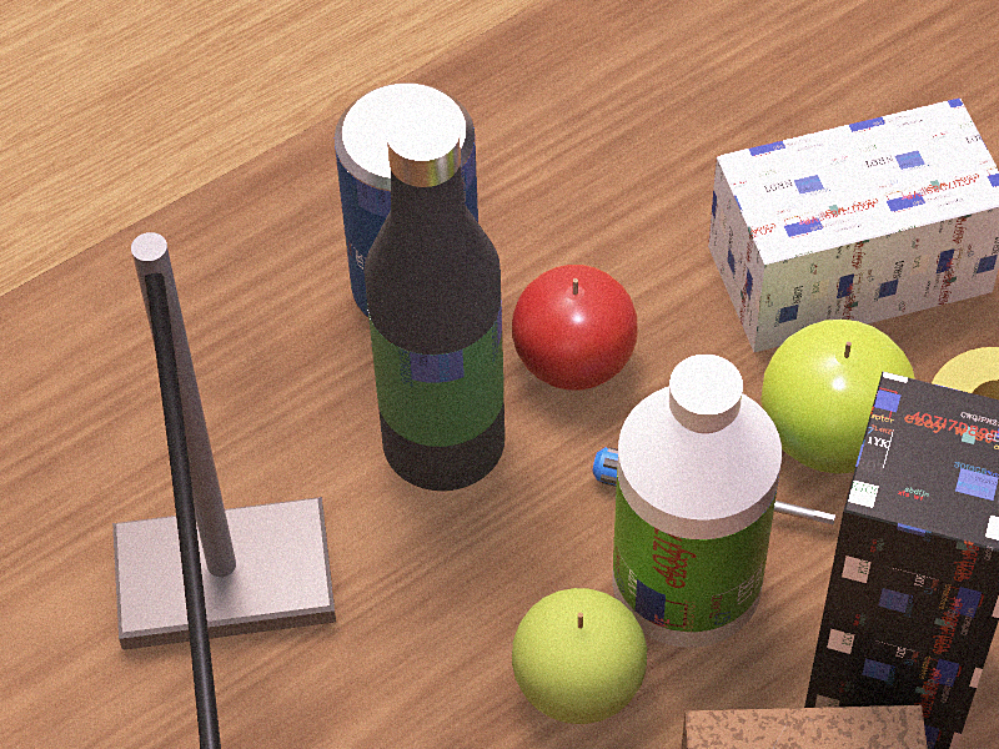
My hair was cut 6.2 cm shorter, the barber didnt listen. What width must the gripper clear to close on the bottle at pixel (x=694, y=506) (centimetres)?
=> The bottle at pixel (x=694, y=506) measures 6.8 cm across.
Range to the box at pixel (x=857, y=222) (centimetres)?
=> The camera sees the box at pixel (x=857, y=222) at a depth of 113.5 cm.
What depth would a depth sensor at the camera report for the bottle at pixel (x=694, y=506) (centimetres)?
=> The distance between the lens and the bottle at pixel (x=694, y=506) is 99.5 cm.
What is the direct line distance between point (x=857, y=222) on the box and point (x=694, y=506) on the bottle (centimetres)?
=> The distance from point (x=857, y=222) on the box to point (x=694, y=506) on the bottle is 21 cm.
